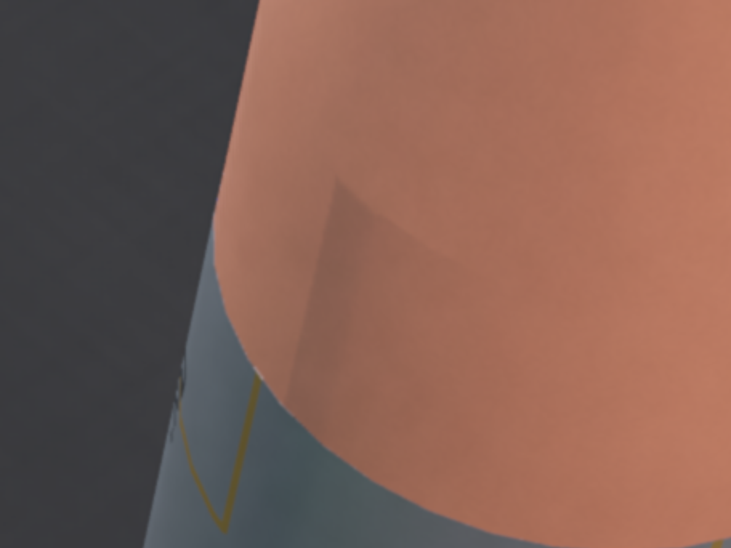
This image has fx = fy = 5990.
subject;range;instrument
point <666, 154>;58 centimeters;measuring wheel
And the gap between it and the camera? 58 centimeters
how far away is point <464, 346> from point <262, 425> About 3.7 centimeters
